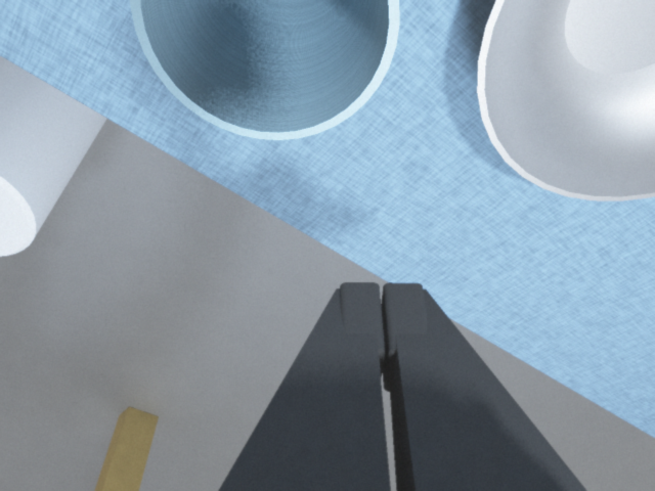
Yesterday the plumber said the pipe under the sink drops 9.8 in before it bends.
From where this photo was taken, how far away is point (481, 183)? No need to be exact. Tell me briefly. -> Maybe 13 in.
